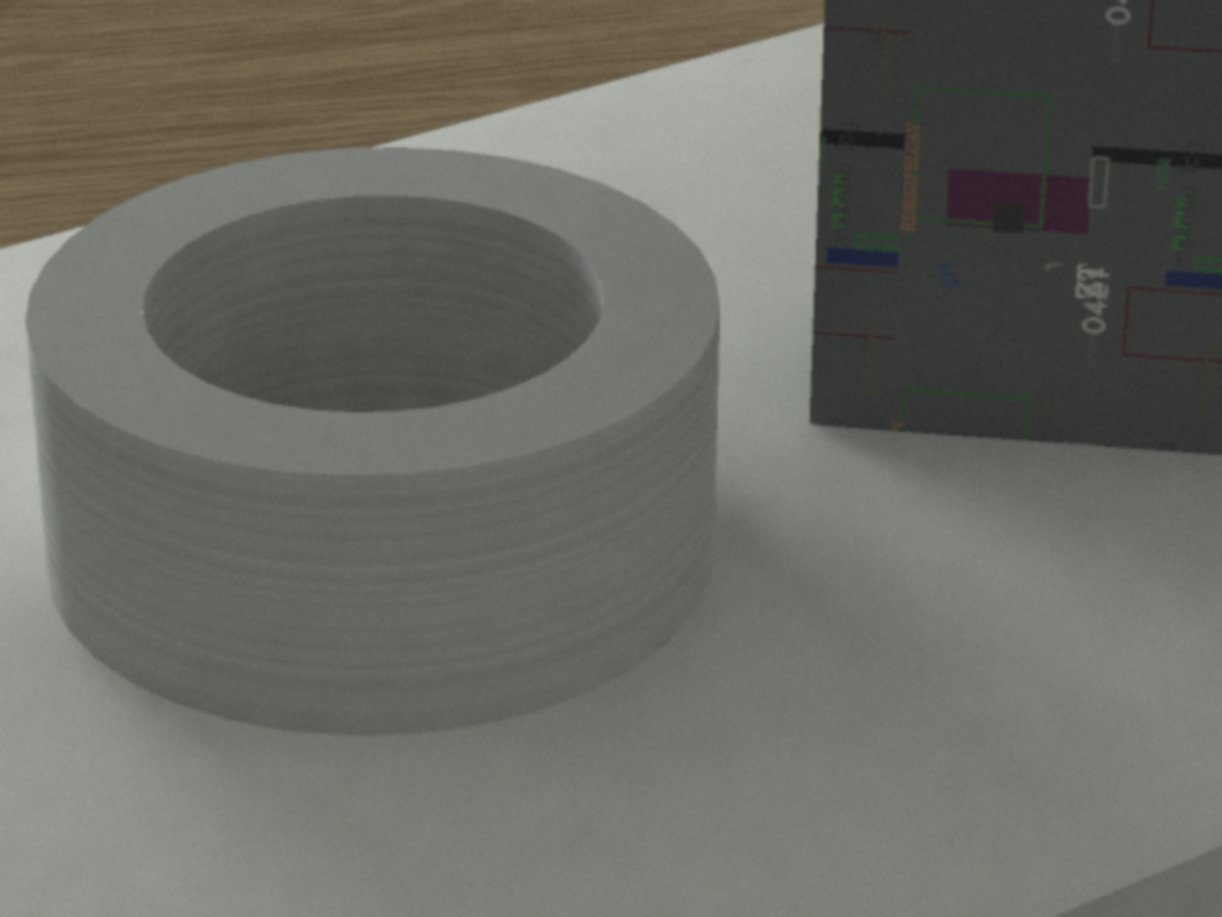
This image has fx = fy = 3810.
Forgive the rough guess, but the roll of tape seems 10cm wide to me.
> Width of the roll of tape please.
About 11.1cm.
